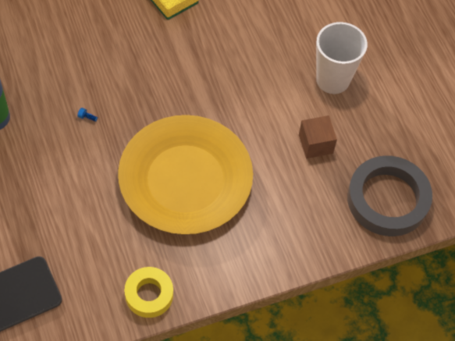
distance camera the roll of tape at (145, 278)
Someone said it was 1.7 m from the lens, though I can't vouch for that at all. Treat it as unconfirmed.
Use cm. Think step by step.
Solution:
True size ≈ 6.1 cm
Endpoints: (125, 292), (172, 292)
Apparent size = 172 − 125 = 47 px
Focal length ≈ 1010 px
Distance from the camera = focal length × true size ÷ apparent size = 1010 × 6.1 ÷ 47 = 131.1 cm
